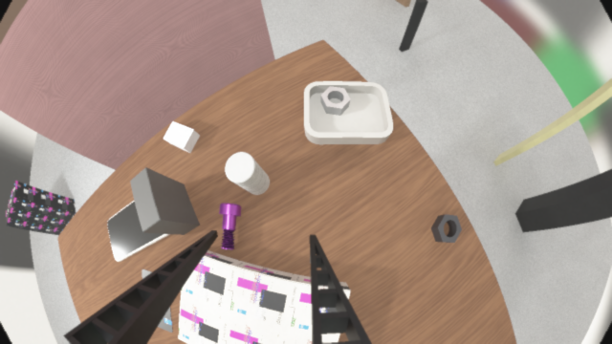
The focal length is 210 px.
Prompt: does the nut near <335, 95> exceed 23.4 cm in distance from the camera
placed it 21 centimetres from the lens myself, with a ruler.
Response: No.

